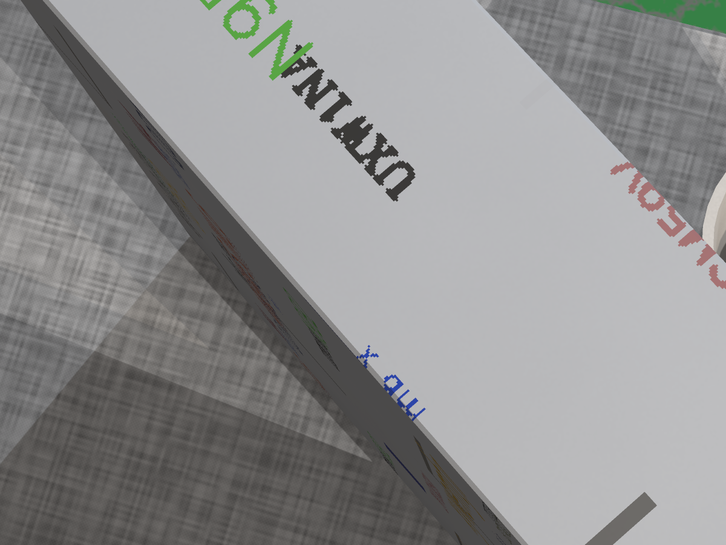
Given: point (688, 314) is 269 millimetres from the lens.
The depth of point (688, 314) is 269 millimetres.
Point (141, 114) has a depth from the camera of 288 millimetres.
